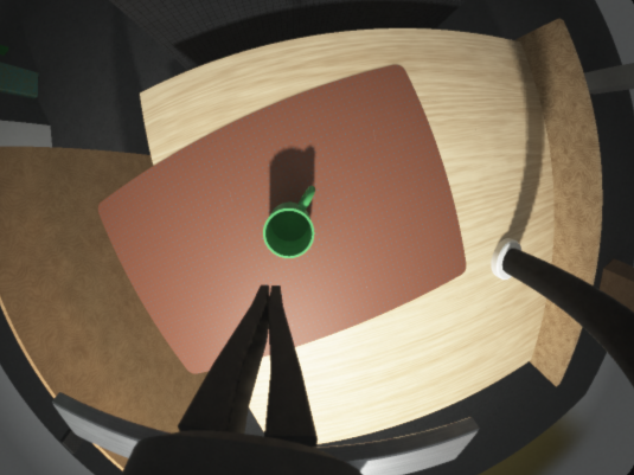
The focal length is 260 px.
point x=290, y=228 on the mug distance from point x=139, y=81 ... 1144 mm
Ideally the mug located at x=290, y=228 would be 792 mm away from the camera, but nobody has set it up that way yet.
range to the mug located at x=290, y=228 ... 413 mm
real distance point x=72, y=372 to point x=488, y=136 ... 965 mm
